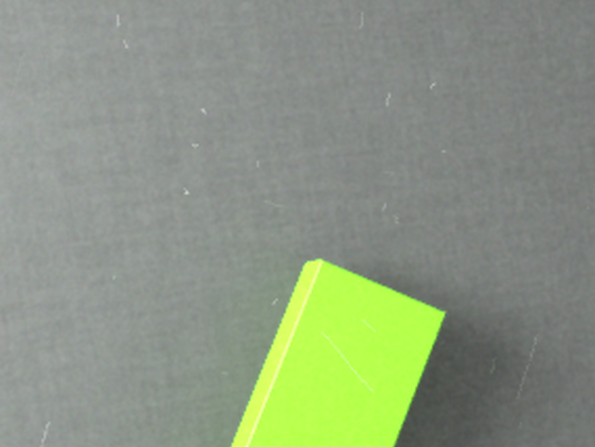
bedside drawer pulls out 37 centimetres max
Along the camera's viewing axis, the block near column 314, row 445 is 32 centimetres out.
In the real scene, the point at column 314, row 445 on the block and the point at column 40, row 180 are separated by 13 centimetres, point to point.
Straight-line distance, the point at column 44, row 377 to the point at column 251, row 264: 8 centimetres.
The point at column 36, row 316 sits 34 centimetres from the camera.
